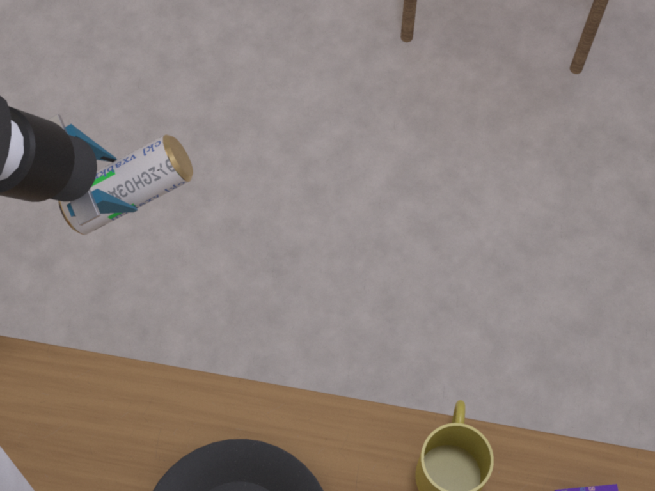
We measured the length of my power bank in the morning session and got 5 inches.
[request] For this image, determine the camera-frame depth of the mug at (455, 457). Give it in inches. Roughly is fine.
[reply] 51 inches.
